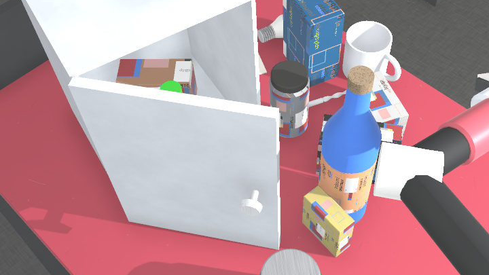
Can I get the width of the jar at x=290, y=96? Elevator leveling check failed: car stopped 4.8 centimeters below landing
6 centimeters.
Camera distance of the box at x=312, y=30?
95.4 centimeters.
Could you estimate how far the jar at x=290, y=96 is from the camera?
91.2 centimeters.
